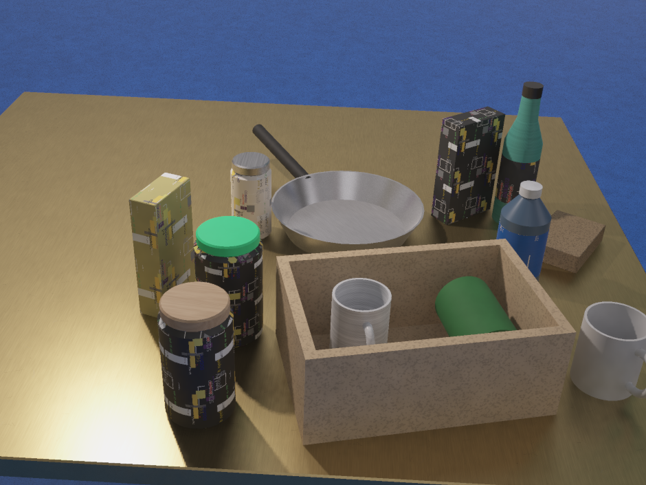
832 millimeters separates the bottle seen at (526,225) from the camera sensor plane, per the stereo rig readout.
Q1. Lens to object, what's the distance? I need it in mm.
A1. 832 millimeters.

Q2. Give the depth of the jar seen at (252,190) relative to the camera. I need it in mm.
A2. About 897 millimeters.

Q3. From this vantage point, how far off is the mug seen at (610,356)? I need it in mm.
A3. About 701 millimeters.

